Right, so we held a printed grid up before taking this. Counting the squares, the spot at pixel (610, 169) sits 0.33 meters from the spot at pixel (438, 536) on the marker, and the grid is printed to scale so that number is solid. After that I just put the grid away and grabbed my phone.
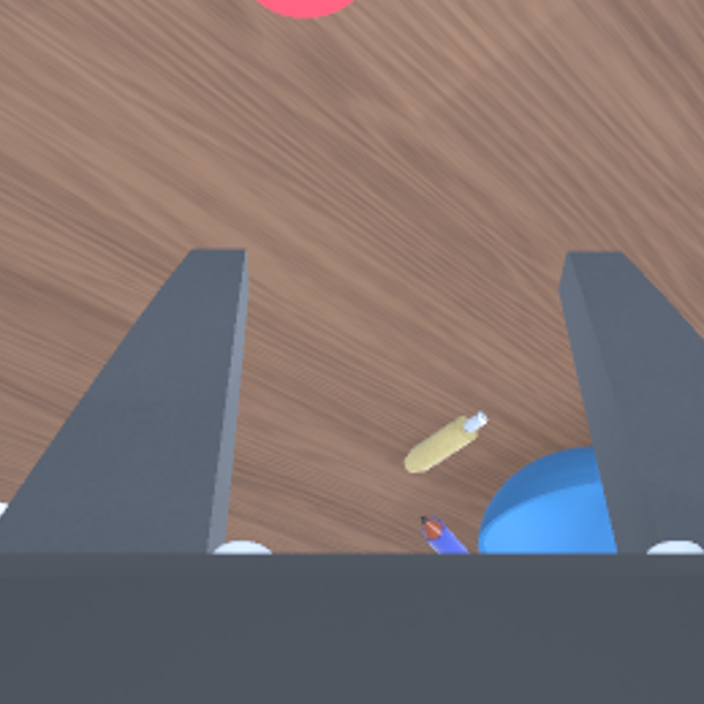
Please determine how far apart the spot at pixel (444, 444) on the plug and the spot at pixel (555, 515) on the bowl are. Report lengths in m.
0.14

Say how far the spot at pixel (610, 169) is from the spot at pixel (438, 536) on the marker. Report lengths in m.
0.33

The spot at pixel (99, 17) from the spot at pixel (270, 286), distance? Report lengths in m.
0.16

